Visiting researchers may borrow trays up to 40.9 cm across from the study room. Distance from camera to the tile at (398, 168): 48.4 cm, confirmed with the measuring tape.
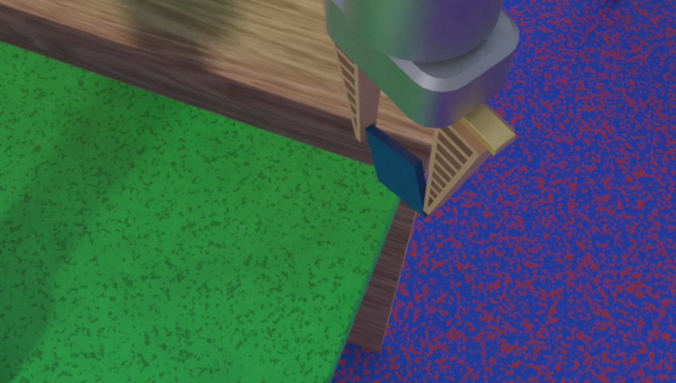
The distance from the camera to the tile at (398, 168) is 48.4 cm.
